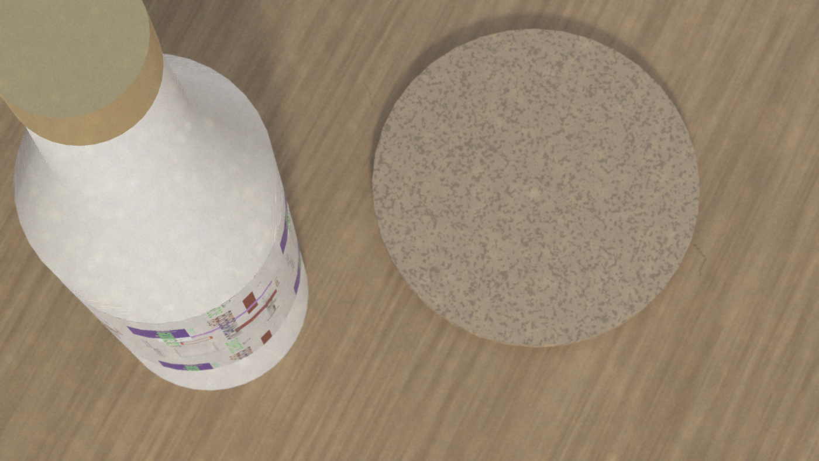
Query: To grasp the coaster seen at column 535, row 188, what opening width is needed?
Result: 10.2 centimeters
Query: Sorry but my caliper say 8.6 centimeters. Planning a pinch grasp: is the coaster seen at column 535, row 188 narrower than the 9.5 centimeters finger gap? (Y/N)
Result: Y
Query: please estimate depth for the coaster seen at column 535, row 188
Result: 43.7 centimeters
